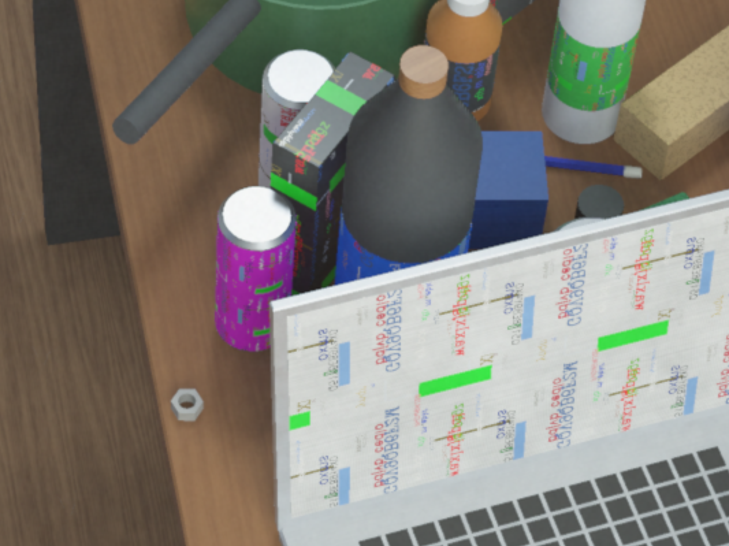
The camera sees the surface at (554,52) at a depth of 2.15 m.
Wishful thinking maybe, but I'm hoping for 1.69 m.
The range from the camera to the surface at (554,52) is 2.15 m.
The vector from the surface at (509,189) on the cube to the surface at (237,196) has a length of 0.22 m.
